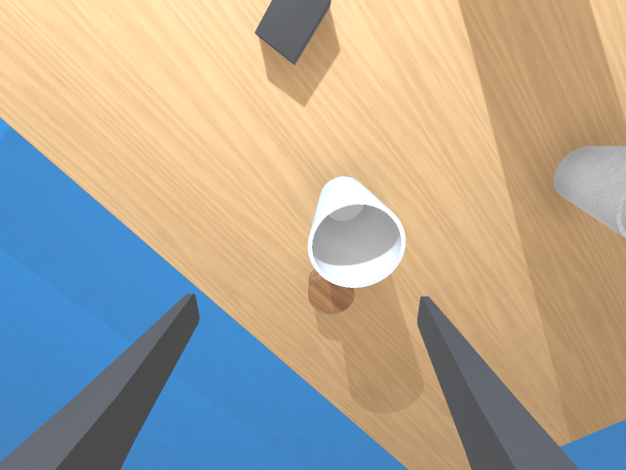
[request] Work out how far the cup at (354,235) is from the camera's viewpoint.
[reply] approx. 27.9 centimeters
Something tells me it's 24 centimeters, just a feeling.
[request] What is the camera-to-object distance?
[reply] approx. 27.9 centimeters
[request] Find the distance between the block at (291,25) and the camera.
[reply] approx. 22.6 centimeters
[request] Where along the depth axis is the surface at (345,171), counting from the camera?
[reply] approx. 29.1 centimeters
